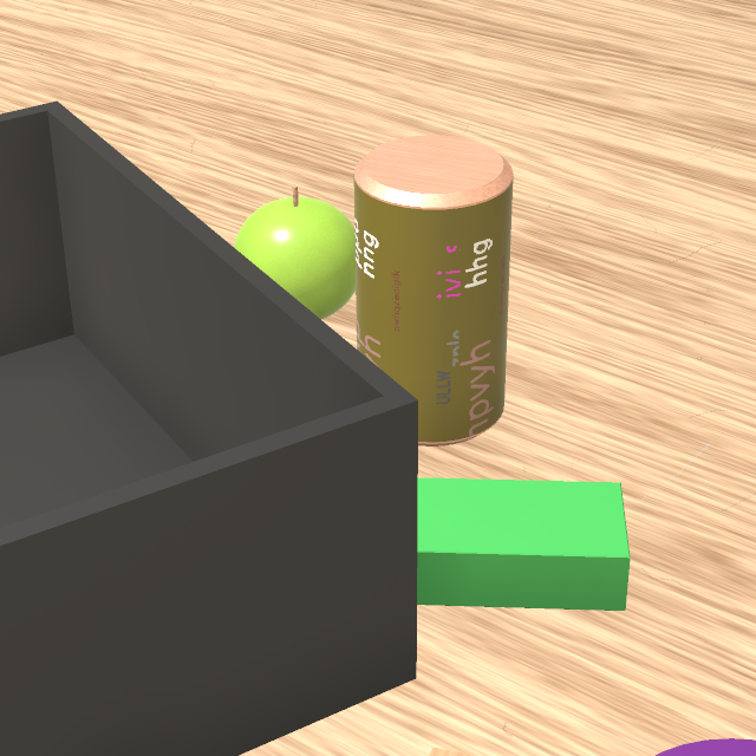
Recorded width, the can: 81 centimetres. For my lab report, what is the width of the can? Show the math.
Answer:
81 centimetres can't be right, so I'll go by the picture.
Depth ≈ 71.0 cm
Endpoints: (356, 290), (508, 290)
Apparent size = 508 − 356 = 152 px
Focal length ≈ 1680 px
Physical size = depth × apparent size / focal length = 71.0 × 152 / 1680 = 6.4 cm
